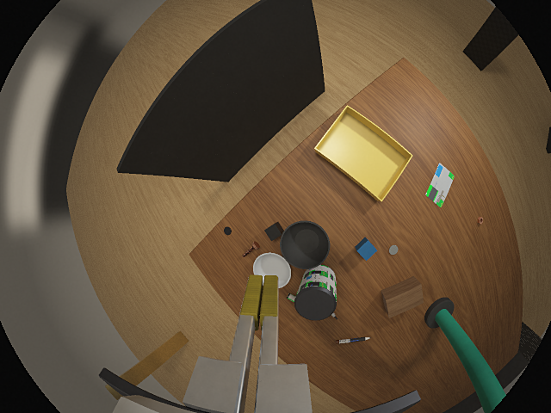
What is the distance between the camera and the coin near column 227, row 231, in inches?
17.3 in.
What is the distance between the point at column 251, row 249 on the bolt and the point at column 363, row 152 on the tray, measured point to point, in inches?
12.6 in.
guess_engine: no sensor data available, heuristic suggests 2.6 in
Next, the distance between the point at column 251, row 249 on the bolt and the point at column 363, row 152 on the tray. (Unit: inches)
12.6 in.
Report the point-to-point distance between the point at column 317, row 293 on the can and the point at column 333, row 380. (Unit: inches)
17.4 in.
